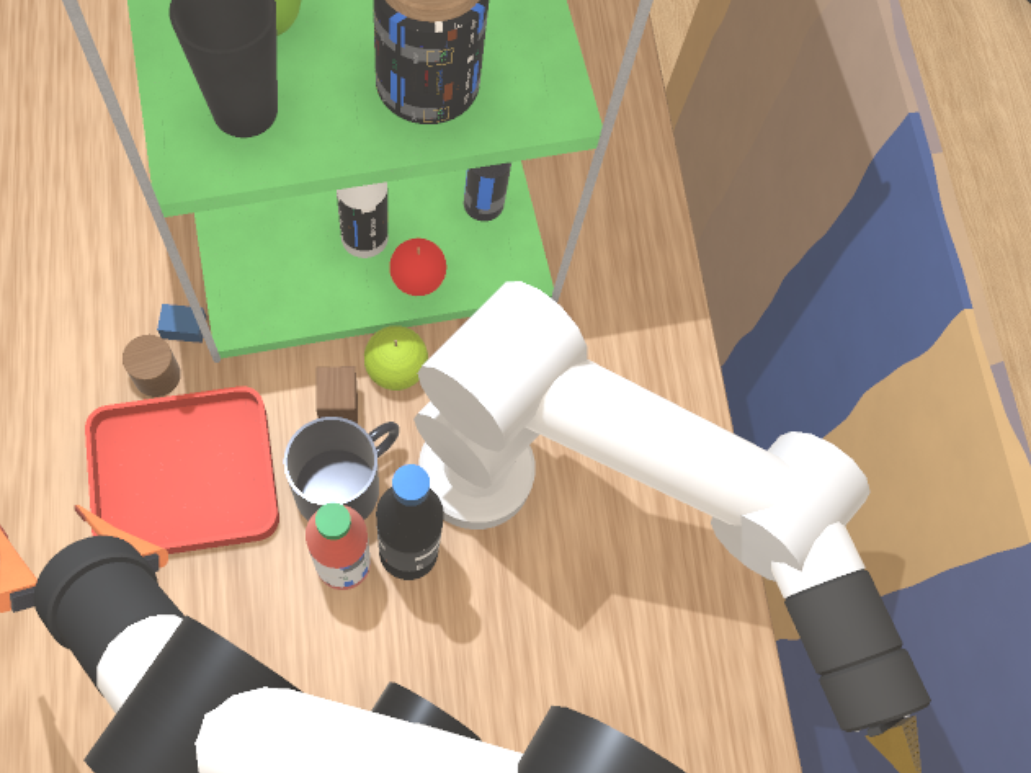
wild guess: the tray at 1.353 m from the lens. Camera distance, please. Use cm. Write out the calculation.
Actual size ~ 18.7 cm
Endpoints: (88, 486), (271, 460)
Apparent size = sqrt((271 - 88)**2 + (486 - 460)**2) = 185 px
Focal length ~ 1010 px
Depth = focal length * actual size / apparent size = 1010 * 18.7 / 185 = 102.1 cm
